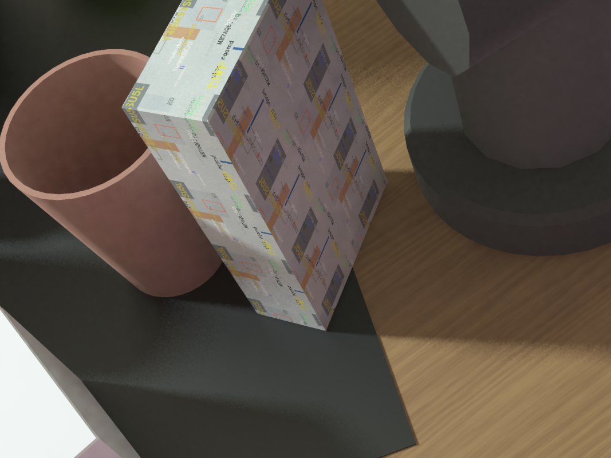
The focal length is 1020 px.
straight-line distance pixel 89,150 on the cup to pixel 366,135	14.2 centimetres.
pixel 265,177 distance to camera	41.5 centimetres.
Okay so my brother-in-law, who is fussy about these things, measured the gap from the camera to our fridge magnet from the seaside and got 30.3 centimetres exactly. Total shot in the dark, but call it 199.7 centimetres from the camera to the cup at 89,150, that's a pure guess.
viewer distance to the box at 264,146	40.9 centimetres.
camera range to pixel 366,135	50.3 centimetres.
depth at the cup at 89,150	52.3 centimetres.
